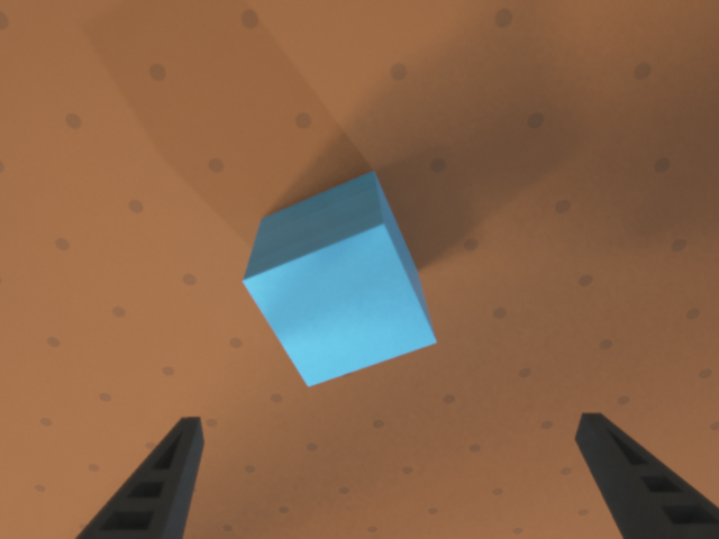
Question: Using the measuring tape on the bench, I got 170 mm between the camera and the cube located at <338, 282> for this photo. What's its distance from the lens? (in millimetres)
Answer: 170 mm.

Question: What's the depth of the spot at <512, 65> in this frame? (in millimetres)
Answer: The depth is 187 mm.

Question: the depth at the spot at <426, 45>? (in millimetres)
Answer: The camera is 182 mm from the spot at <426, 45>.

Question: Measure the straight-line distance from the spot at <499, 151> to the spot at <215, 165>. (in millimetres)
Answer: Straight line: 106 mm.

